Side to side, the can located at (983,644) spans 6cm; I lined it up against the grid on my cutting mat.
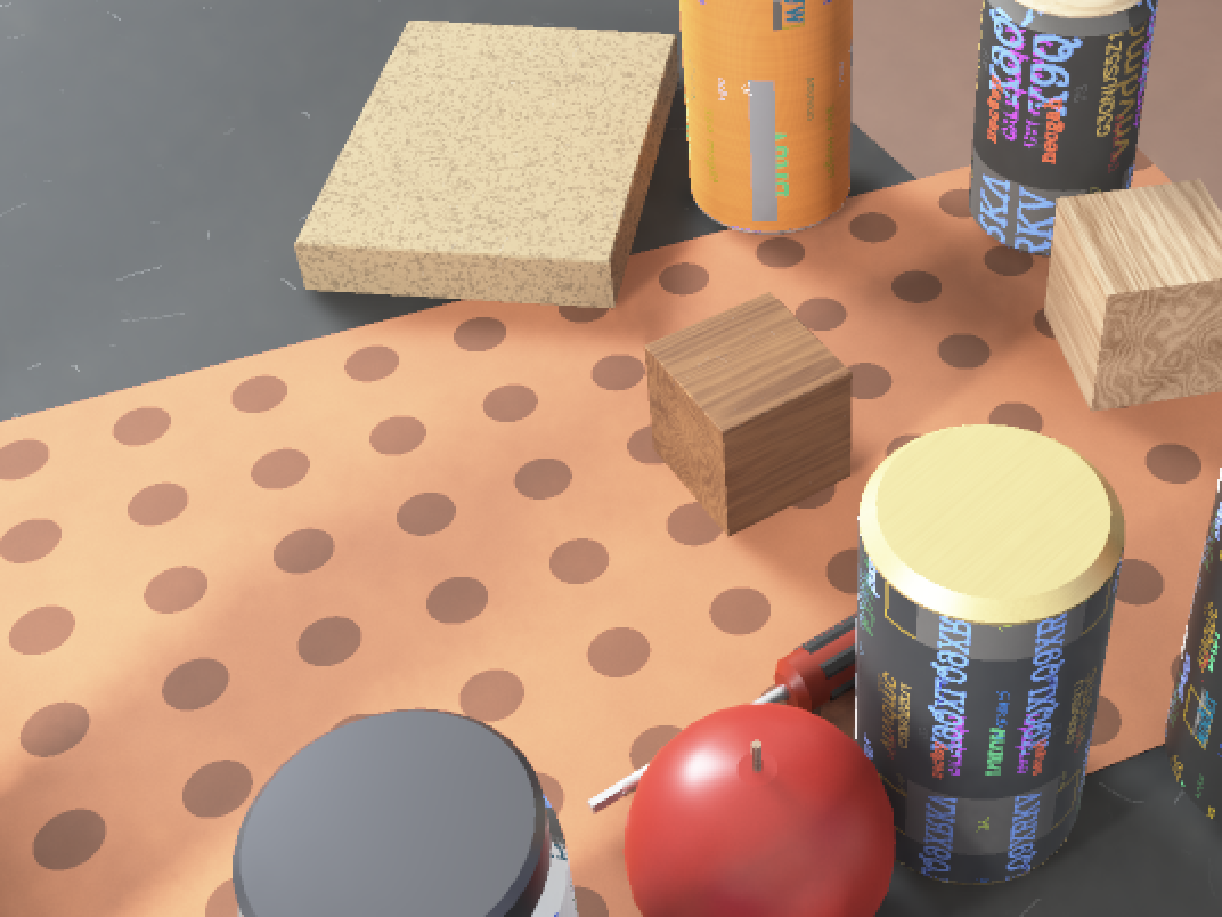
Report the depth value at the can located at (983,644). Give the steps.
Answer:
Actual span ≈ 6.0 cm, as given
Edge pixels: (855, 645), (1103, 663)
Apparent span = √((1103 − 855)² + (663 − 645)²) = 249 px
Focal length ≈ 1740 px
Depth = focal length × actual span / apparent span = 1740 × 6.0 / 249 = 41.9 cm
